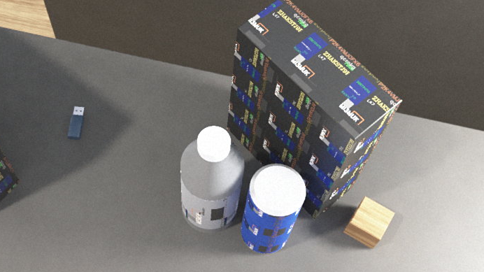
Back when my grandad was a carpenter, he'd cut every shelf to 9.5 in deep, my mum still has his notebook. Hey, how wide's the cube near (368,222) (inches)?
That'd be about 1.4 in.

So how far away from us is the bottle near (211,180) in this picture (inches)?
Estimated at 25 in.

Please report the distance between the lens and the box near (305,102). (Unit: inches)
Depth: 23.8 in.

